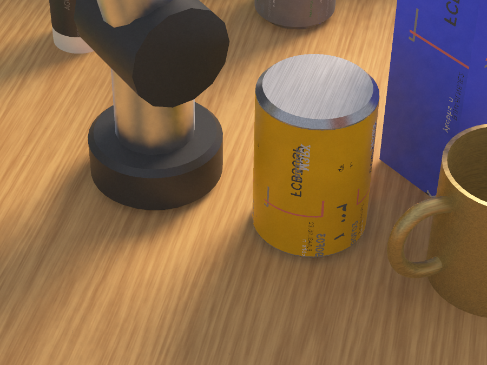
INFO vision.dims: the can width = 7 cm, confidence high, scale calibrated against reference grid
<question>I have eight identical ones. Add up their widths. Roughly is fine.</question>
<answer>56 cm</answer>
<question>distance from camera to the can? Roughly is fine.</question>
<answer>68 cm</answer>
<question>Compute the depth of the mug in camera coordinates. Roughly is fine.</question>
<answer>66 cm</answer>
